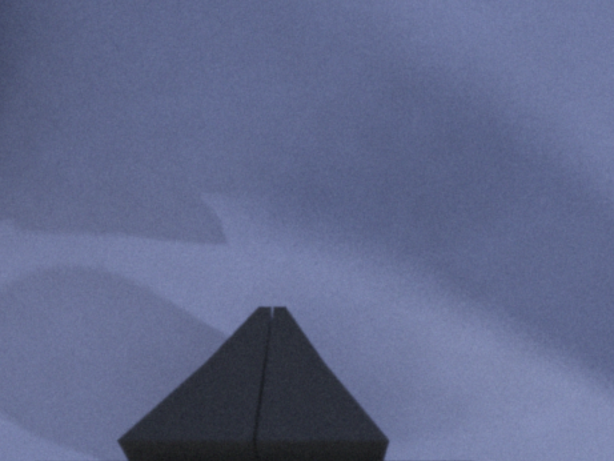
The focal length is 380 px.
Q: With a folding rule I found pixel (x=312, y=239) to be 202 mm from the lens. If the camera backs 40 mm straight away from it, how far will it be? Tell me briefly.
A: Going by the figure you gave, it's 242 mm.
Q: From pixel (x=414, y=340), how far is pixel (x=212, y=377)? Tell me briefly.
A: The straight-line distance between pixel (x=414, y=340) and pixel (x=212, y=377) is 136 mm.
